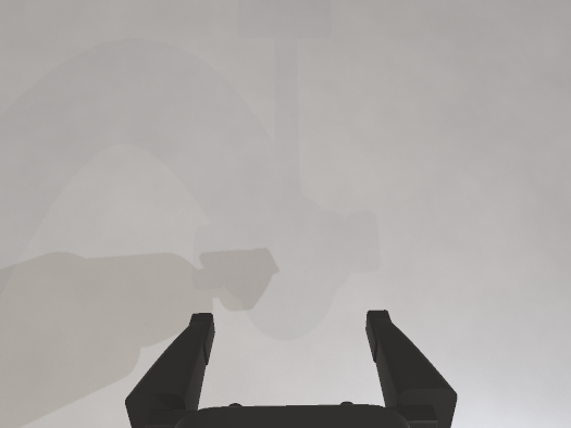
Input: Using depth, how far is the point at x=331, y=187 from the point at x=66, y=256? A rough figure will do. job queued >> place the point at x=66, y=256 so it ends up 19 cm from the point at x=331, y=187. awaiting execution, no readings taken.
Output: Around 16 cm, point to point.
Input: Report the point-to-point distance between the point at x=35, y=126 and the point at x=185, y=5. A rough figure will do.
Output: About 14 cm.
